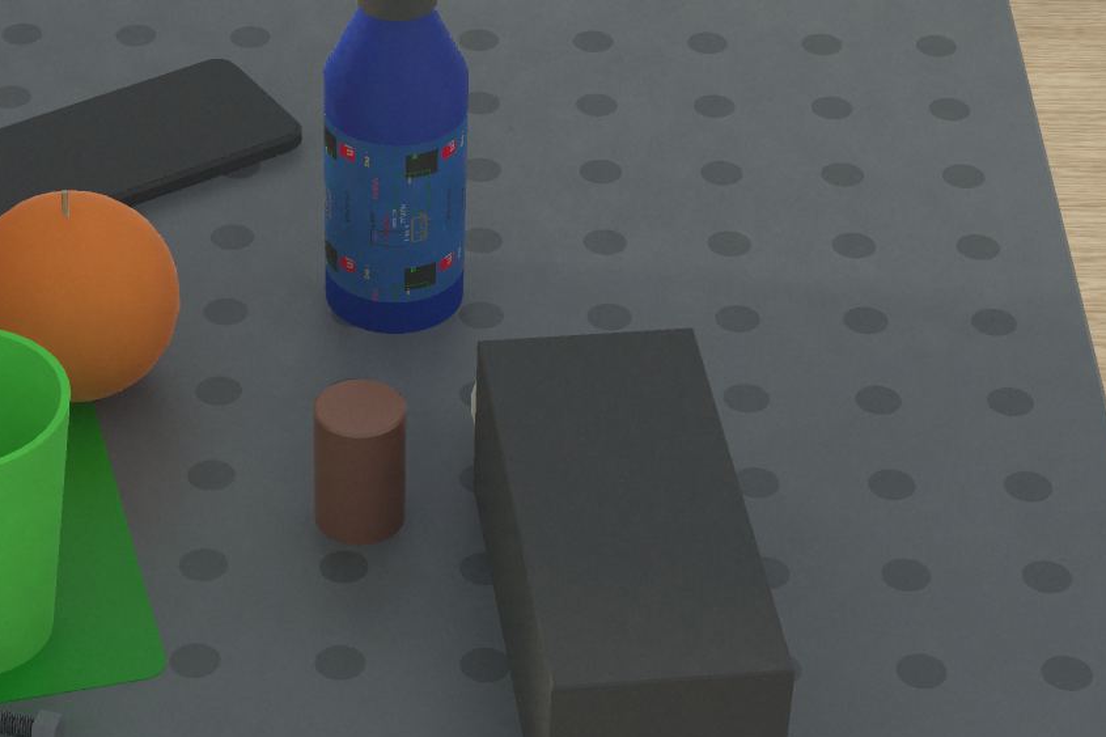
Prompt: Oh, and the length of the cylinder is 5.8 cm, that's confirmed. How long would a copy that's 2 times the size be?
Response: That would be 11.6 cm.

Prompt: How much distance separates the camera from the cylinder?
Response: It's 112.7 cm away.

